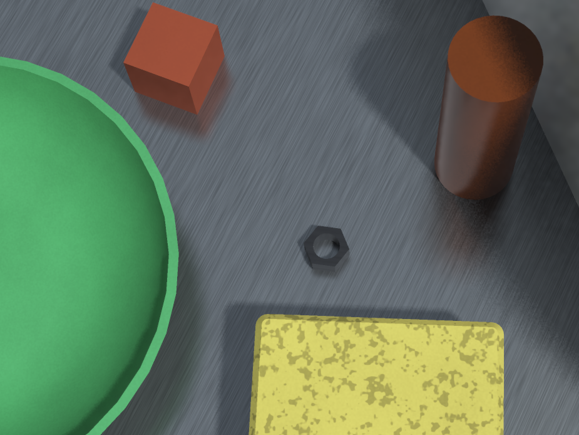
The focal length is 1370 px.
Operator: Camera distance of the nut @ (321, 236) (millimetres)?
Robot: 442 millimeters
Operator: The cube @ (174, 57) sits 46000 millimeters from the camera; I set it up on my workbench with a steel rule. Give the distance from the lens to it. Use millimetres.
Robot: 46000 millimeters can't be right. It looks like about 444 millimeters.
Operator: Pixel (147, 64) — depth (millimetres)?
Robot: 444 millimeters
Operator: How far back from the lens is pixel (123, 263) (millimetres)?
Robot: 436 millimeters
